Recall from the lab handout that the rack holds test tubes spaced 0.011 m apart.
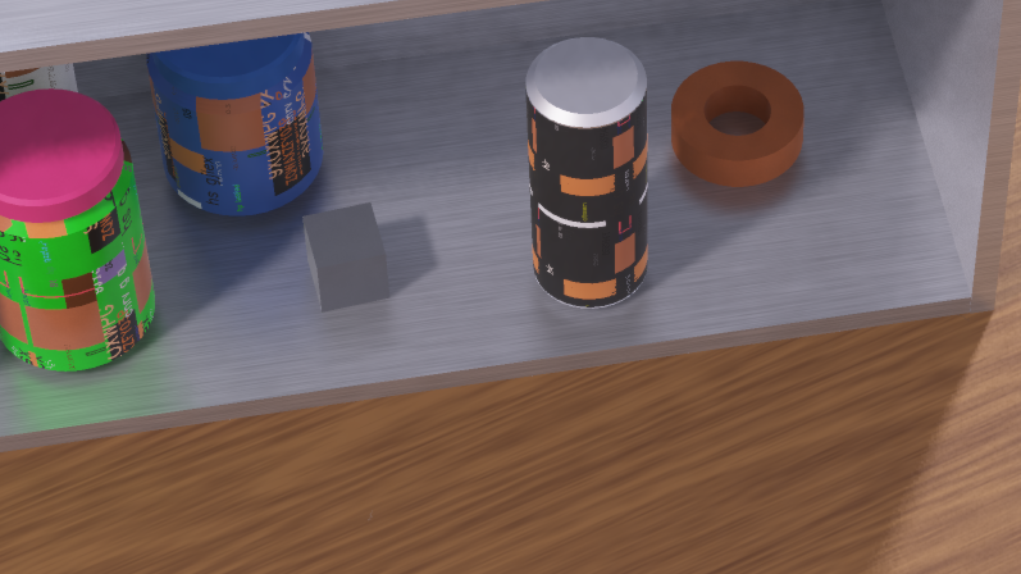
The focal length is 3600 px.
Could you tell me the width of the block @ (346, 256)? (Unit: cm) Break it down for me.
Depth: about 163.3 cm
Endpoints: (309, 265), (384, 249)
Size in pixels = sqrt((384 - 309)^2 + (265 - 249)^2) = 77 px
Actual size = depth * size in pixels / focal length = 163.3 * 77 / 3600 = 3.5 cm
